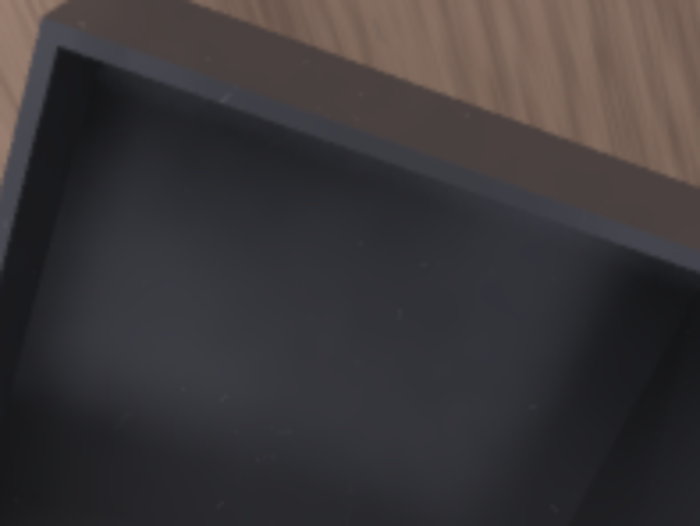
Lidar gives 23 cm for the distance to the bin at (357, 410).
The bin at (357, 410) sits 23 cm from the camera.
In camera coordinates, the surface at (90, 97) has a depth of 21 cm.
